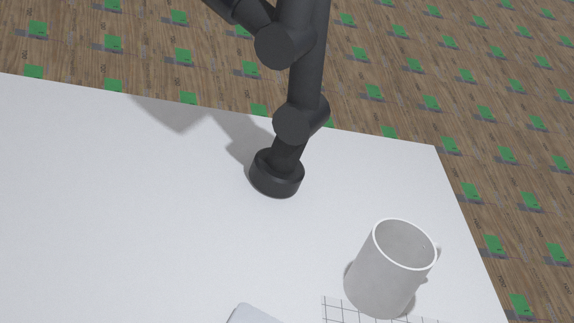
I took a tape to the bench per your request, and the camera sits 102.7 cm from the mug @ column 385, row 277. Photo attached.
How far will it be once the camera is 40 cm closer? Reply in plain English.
That would be 62.7 cm.
